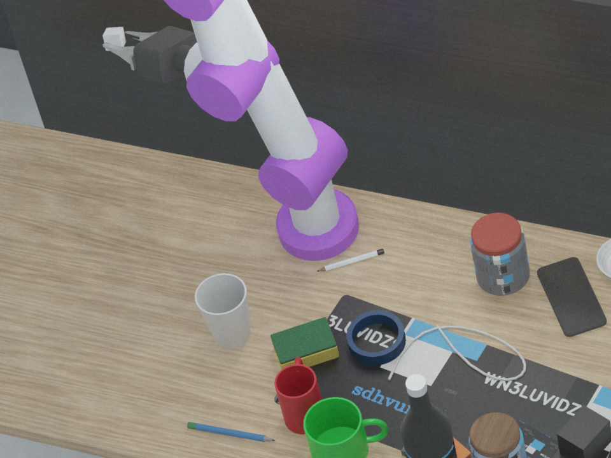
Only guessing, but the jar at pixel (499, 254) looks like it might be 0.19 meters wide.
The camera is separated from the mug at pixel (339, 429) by 4.71 meters.
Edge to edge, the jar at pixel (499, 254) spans 0.09 meters.
